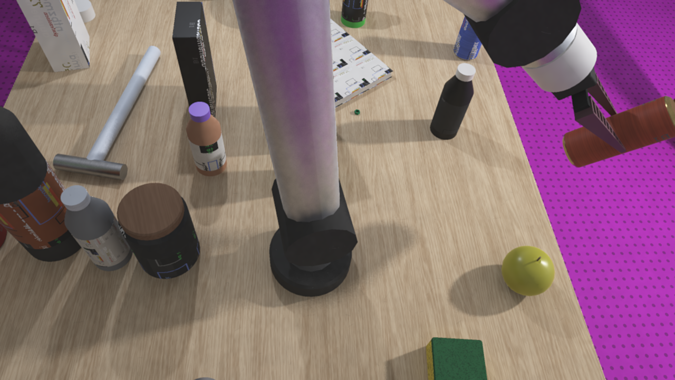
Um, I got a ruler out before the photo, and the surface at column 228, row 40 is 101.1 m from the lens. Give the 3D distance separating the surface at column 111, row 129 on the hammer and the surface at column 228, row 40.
32.2cm
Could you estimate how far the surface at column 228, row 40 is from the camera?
101.1 m can't be right. It looks like about 101.1cm.
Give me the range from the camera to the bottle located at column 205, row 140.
73.8cm
